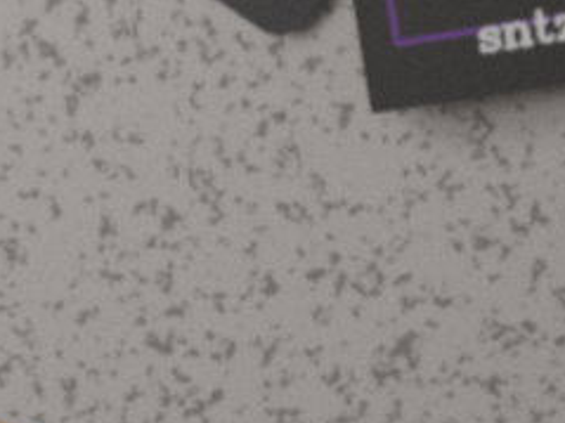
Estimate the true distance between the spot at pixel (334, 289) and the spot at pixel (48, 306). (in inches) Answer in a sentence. The Euclidean distance from the spot at pixel (334, 289) to the spot at pixel (48, 306) measures 2.6 inches.
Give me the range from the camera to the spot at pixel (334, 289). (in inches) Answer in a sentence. The depth of the spot at pixel (334, 289) is 9.3 inches.
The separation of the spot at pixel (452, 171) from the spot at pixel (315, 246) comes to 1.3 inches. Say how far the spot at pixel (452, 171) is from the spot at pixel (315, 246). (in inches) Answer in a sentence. A string stretched from the spot at pixel (452, 171) to the spot at pixel (315, 246) would measure 1.3 inches.
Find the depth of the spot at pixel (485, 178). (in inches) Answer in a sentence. The range from the camera to the spot at pixel (485, 178) is 8.3 inches.
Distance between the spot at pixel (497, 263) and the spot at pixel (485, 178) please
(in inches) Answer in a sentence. The Euclidean distance from the spot at pixel (497, 263) to the spot at pixel (485, 178) measures 0.7 inches.
